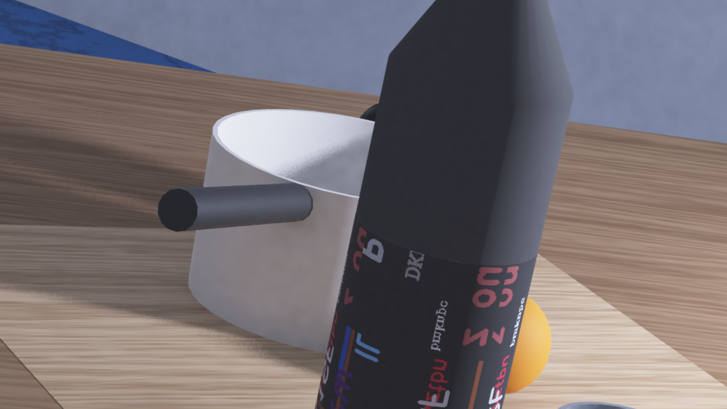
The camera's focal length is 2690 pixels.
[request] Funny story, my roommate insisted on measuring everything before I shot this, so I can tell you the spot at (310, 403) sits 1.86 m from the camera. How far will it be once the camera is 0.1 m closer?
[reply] 1.76 m
